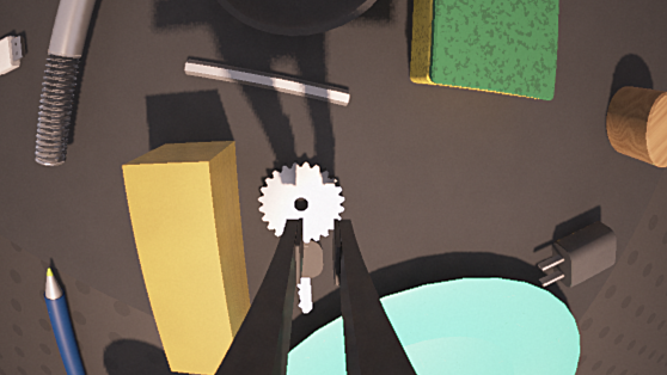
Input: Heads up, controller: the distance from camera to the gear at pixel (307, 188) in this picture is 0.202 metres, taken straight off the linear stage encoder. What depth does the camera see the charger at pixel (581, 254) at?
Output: 0.205 metres
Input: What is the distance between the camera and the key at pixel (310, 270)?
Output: 0.222 metres
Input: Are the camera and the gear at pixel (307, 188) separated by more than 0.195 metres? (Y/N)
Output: Y
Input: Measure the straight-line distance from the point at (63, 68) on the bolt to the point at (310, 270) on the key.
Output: 0.192 metres
